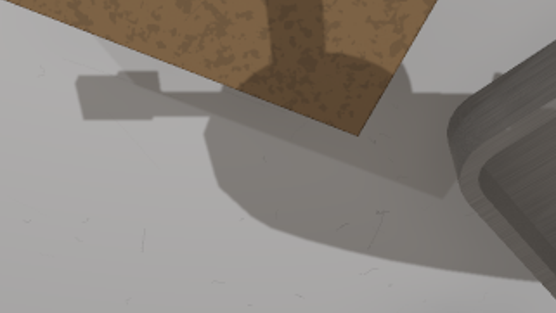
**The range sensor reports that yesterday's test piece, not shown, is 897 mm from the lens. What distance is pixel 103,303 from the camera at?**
Close to 306 mm.

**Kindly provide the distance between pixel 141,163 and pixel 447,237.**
Approximately 125 mm.

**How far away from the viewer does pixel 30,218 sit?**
It's about 279 mm away.

